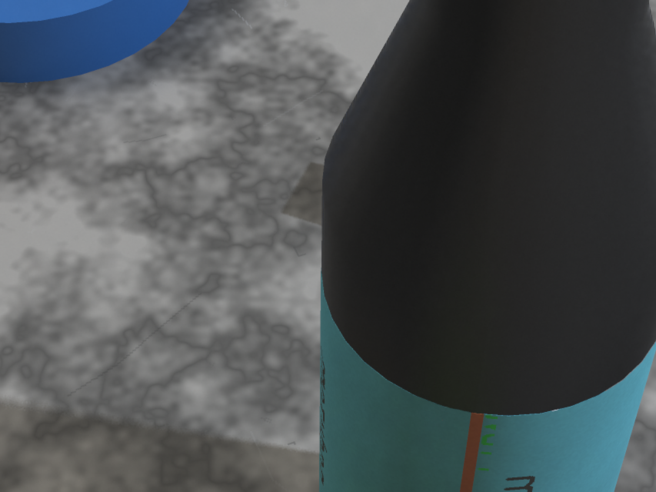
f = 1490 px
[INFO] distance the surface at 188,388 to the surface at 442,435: 5.7in
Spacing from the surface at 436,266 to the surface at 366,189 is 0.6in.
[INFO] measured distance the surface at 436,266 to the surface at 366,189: 0.6in
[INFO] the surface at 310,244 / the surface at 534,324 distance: 7.2in
